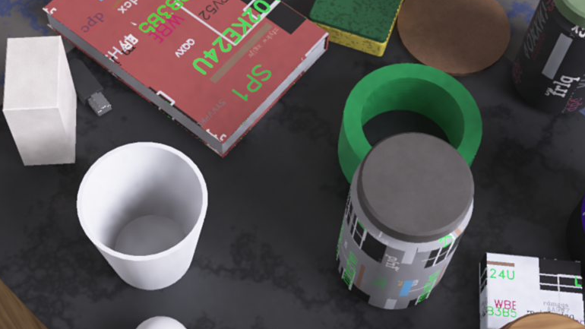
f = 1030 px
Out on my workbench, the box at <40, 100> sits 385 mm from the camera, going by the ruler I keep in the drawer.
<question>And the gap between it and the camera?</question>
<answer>385 mm</answer>
